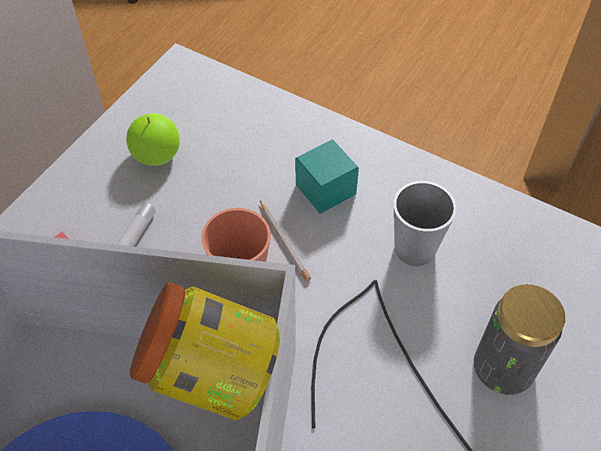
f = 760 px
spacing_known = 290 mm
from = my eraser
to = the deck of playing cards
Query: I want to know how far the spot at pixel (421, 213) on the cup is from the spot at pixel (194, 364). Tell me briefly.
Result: Close to 381 mm.
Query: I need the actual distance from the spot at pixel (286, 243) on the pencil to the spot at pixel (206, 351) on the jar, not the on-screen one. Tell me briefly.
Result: Roughly 315 mm.
